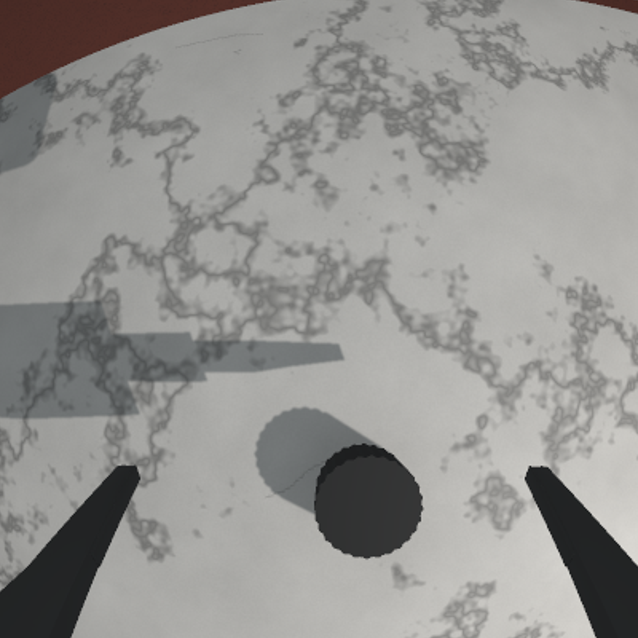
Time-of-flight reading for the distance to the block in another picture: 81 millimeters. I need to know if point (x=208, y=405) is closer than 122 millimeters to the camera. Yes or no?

No

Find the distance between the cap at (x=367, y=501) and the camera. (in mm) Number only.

117

